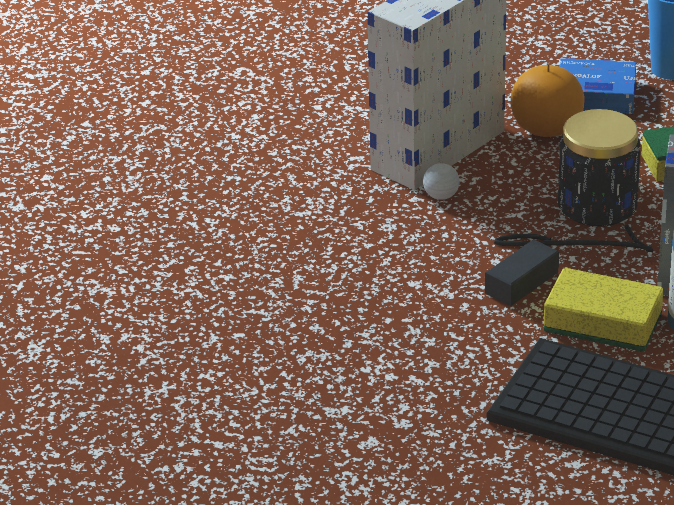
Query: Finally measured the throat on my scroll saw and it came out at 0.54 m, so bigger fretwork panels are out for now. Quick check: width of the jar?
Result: 0.08 m.
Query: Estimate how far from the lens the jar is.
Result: 2.54 m.
